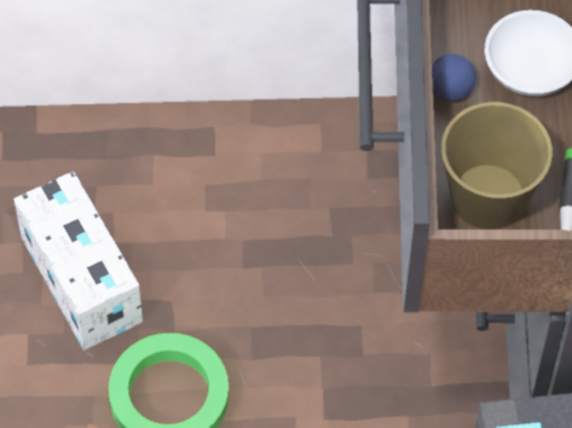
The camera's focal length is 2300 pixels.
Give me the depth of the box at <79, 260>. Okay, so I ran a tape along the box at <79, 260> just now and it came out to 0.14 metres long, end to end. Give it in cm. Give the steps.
True size = 14.0 cm (your figure)
Edges: (39, 188), (119, 332)
Size in pixels = sqrt((119 - 39)^2 + (332 - 188)^2) = 165 px
Depth = focal length * true size / size in pixels = 2300 * 14.0 / 165 = 195.2 cm
